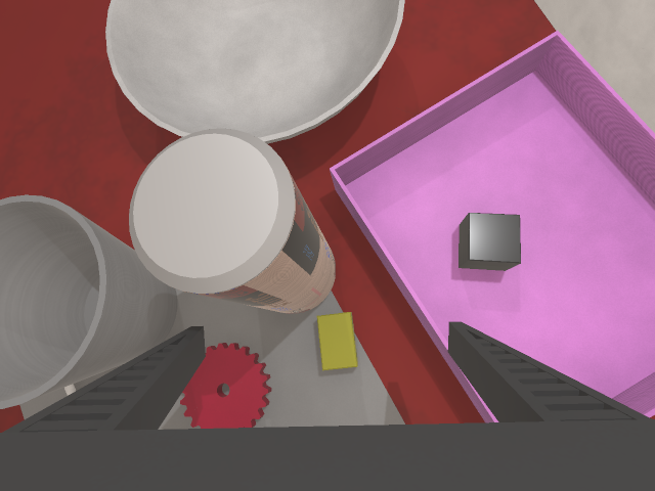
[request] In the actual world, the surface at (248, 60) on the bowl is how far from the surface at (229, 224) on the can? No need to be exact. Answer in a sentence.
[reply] That's roughly 8 in.
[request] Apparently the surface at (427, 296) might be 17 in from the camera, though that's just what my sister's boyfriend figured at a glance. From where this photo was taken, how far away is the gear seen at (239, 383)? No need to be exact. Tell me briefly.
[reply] Approximately 9 in.
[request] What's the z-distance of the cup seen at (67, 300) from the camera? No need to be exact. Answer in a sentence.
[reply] It's roughly 10 in from the lens.
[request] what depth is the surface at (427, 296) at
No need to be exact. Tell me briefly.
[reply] 9 in, roughly.
